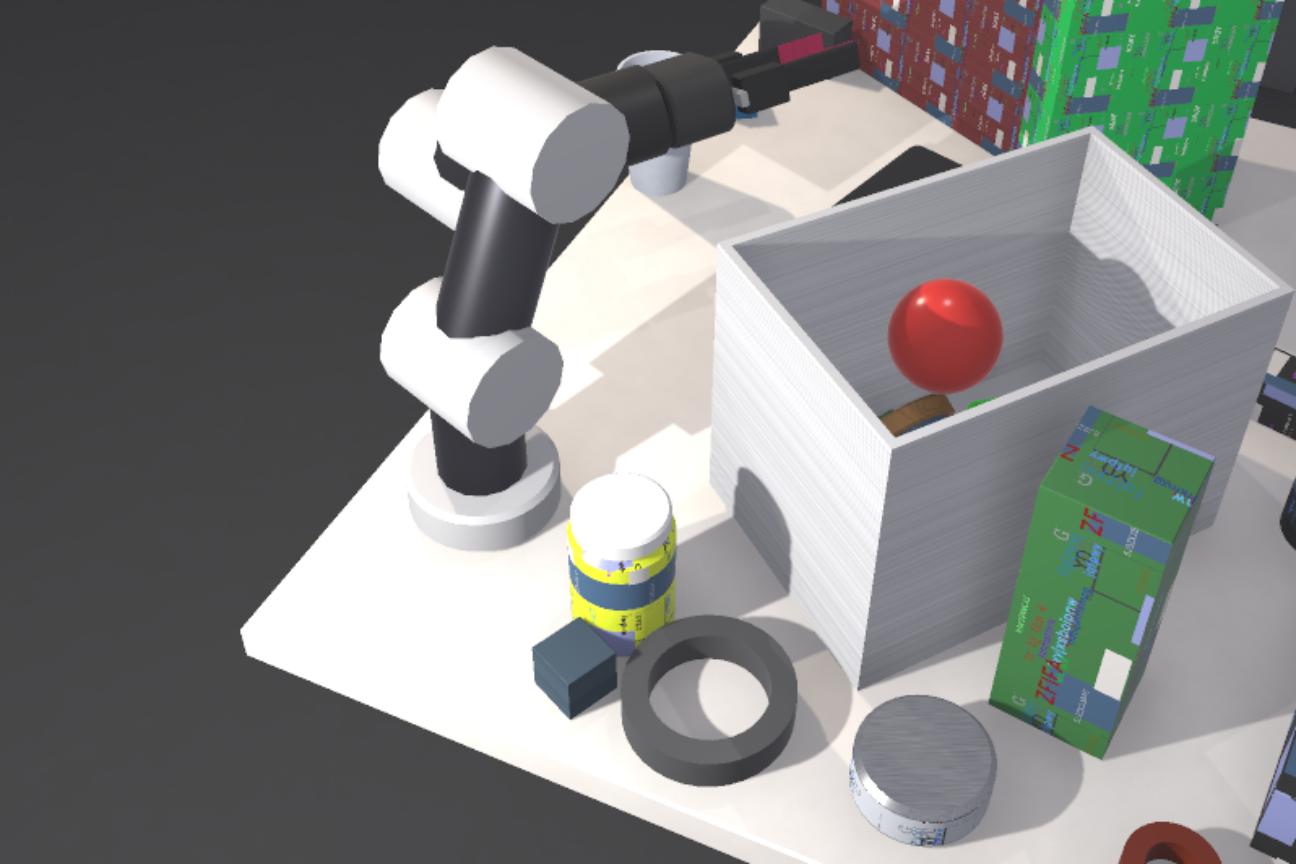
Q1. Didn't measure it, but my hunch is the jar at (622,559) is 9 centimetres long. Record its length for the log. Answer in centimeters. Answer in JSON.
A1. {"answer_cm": 12}

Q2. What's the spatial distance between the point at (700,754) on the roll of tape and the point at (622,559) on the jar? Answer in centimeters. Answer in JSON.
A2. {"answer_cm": 12}

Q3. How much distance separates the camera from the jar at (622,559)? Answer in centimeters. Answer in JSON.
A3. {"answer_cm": 93}

